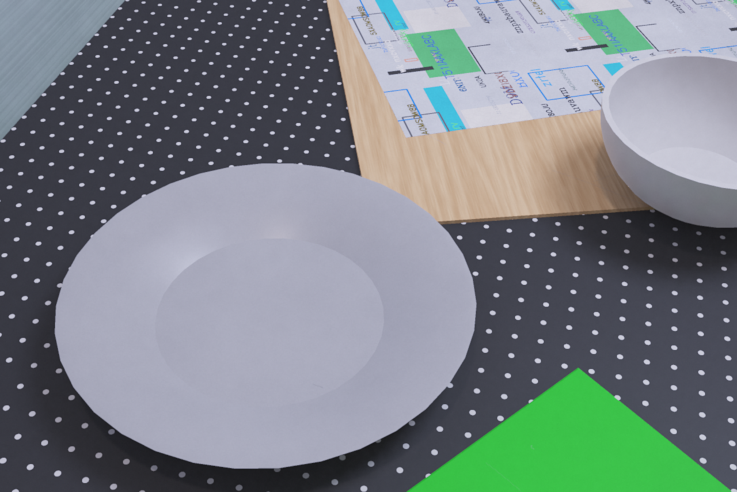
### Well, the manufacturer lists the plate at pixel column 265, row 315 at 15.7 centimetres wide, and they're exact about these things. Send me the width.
15.7 centimetres

